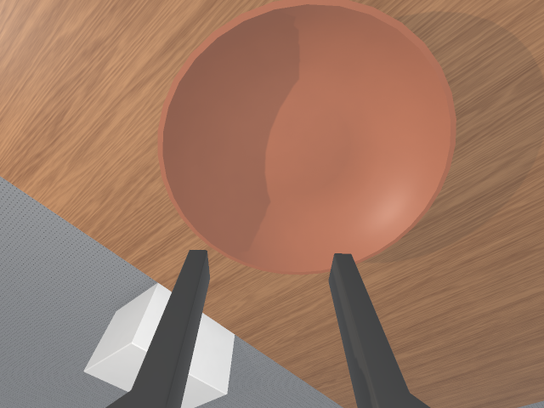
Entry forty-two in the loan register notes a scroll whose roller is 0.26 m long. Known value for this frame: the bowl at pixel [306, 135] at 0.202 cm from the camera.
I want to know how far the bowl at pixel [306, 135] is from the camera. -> That 0.202 cm doesn't fit this picture. I'd estimate 0.202 m.
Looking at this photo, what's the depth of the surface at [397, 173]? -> approx. 0.202 m
